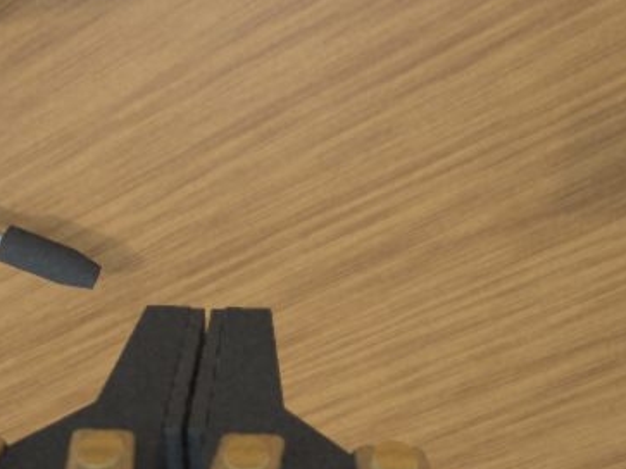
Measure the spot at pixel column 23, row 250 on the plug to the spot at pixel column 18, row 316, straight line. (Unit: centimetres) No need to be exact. 3
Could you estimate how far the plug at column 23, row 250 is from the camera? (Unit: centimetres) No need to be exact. 14
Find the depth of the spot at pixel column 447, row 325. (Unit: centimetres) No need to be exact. 16
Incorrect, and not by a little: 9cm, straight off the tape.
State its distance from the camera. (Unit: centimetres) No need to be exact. 9
